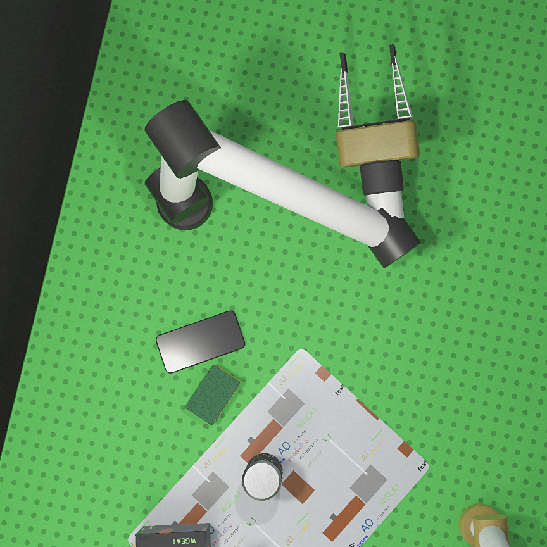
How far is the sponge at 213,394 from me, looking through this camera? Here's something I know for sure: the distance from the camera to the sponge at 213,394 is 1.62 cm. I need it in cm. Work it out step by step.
1.62 cm can't be right, so I'll go by the picture.
Actual size: about 9.1 cm
Endpoints: (198, 416), (227, 373)
Apparent size = sqrt((227 - 198)^2 + (416 - 373)^2) = 52 px
Focal length: about 910 px
Depth = focal length * actual size / apparent size = 910 * 9.1 / 52 = 159.2 cm
